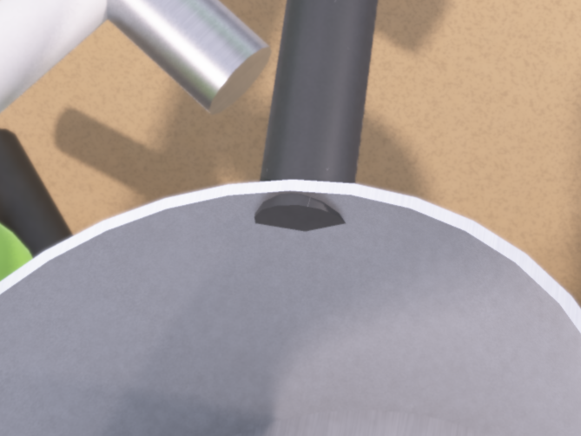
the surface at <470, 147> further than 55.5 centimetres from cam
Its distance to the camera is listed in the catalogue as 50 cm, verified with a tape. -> No.
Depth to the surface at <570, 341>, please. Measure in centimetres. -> Approx. 29 centimetres.
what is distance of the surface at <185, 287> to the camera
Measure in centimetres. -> Approx. 33.1 centimetres.
